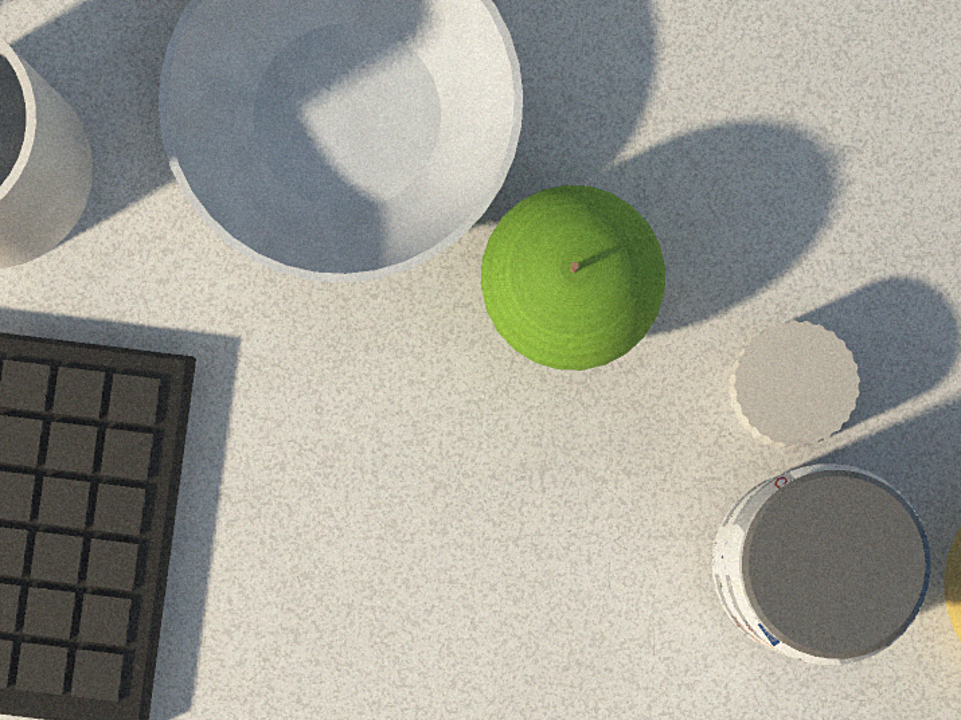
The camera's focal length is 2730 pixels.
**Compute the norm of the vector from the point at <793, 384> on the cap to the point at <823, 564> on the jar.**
103 mm

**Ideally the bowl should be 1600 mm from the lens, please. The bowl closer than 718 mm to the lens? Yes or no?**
no

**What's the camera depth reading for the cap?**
925 mm

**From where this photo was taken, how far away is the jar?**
838 mm

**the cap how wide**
43 mm

